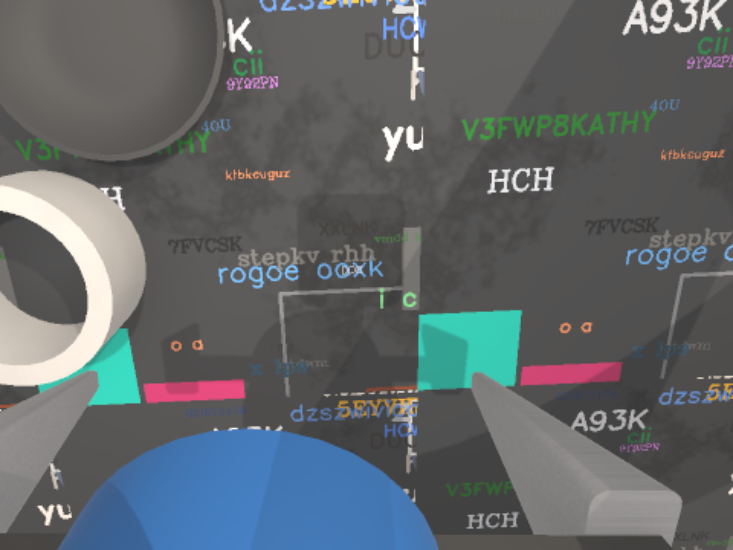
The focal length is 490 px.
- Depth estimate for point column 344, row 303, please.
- 28.2 centimetres
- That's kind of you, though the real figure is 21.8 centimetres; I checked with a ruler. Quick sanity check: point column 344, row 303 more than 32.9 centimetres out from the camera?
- no
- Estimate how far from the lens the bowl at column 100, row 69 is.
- 17.5 centimetres
